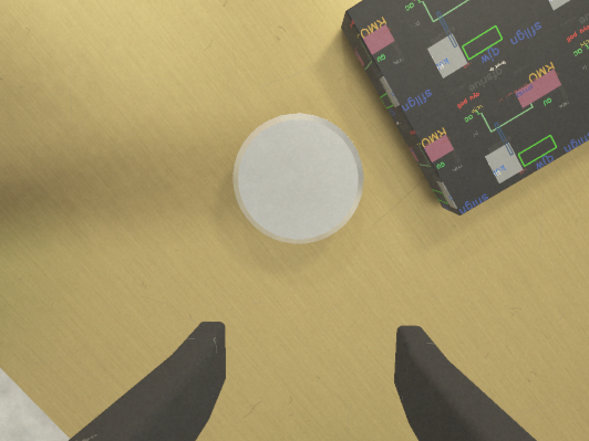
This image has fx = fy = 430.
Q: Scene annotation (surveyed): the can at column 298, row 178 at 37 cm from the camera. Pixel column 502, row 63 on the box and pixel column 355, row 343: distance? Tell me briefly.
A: It comes to 29.9 cm.
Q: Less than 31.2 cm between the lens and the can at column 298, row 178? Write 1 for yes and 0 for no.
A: 0
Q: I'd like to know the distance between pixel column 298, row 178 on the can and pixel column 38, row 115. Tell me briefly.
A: It comes to 25.7 cm.
